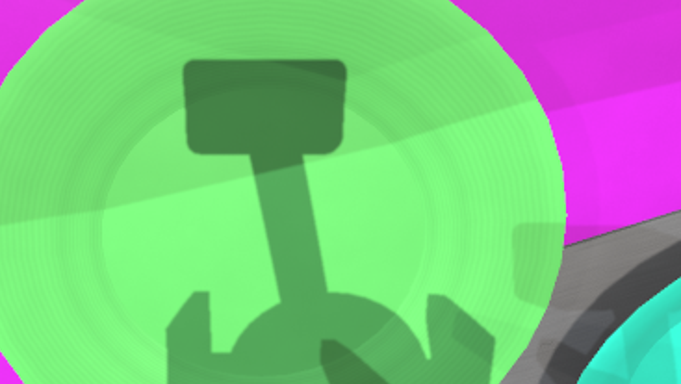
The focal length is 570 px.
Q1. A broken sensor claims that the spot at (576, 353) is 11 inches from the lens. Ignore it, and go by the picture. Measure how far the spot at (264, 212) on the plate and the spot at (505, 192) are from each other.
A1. Somewhere around 3.3 inches.

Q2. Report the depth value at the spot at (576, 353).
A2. 10 inches from the camera.

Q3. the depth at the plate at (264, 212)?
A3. Its depth is about 8 inches.

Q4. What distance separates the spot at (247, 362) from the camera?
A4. Close to 9 inches.

